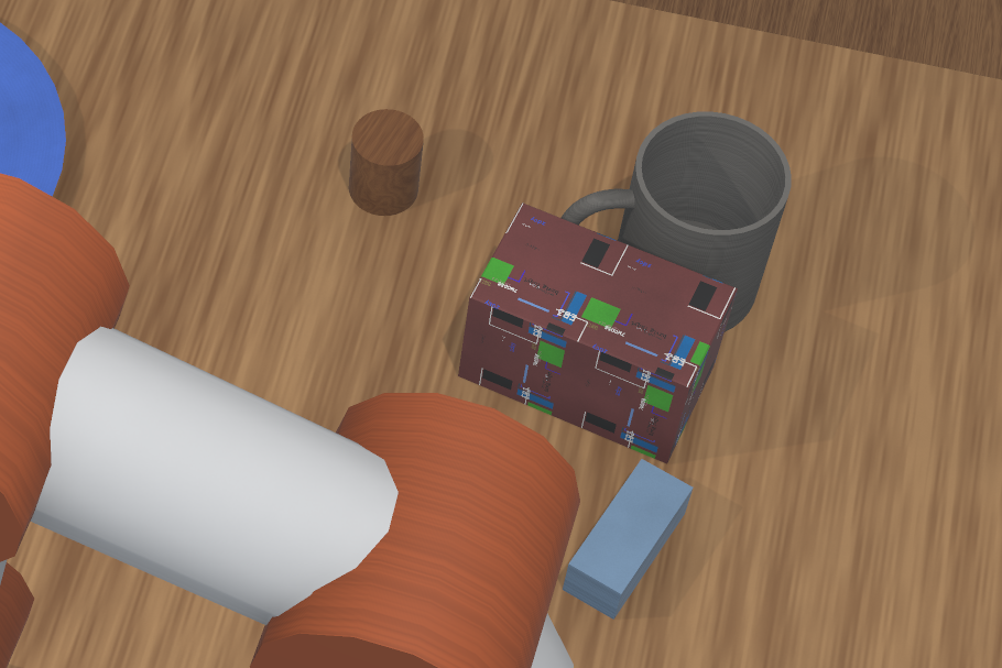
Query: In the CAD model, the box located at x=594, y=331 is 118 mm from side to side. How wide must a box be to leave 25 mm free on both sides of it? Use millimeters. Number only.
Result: 168
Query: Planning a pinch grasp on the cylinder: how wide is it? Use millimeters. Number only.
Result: 36
